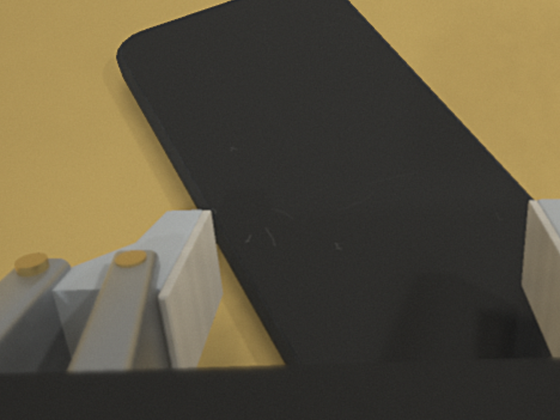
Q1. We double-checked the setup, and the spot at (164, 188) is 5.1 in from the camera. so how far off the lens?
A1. 5.1 in

